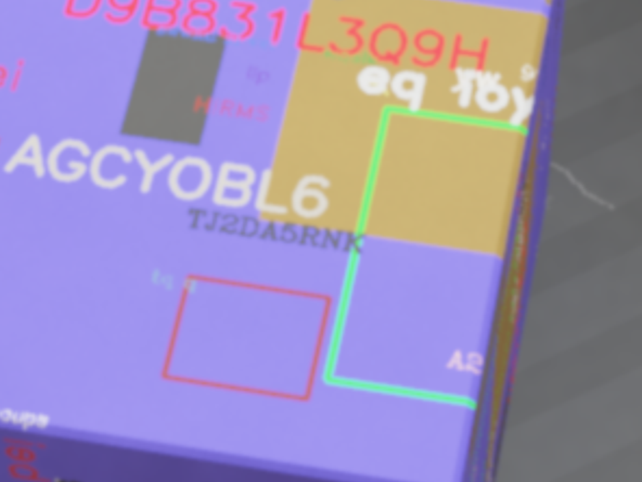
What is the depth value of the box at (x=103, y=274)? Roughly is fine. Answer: 35 centimetres
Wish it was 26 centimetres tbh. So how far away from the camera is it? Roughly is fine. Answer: 35 centimetres
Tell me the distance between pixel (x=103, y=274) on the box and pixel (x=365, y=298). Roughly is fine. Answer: 3 centimetres
